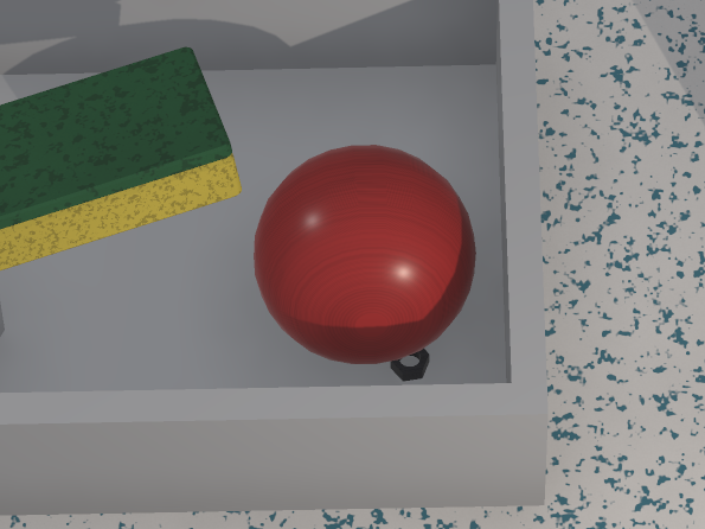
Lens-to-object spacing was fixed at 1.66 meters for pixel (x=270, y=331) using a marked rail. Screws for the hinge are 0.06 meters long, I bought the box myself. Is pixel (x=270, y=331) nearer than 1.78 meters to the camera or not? Yes.
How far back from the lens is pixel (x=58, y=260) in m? 1.67 meters.
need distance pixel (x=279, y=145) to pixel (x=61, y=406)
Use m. 0.15 meters.
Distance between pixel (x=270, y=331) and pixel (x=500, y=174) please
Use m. 0.09 meters.
